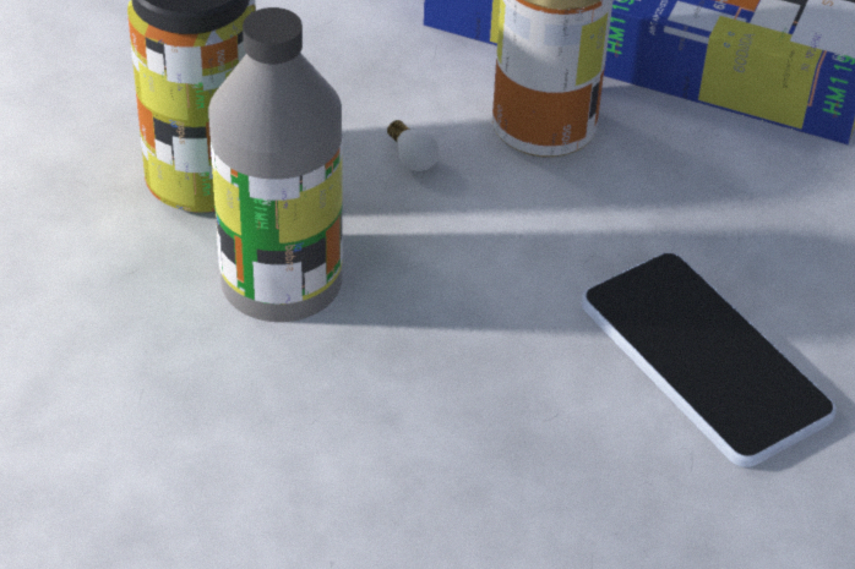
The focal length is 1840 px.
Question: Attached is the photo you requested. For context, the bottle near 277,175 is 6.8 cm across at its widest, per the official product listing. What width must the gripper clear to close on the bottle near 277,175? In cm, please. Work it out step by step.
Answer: Actual size ≈ 6.8 cm (as stated)
No estimate is needed, so the answer is 6.8 cm.
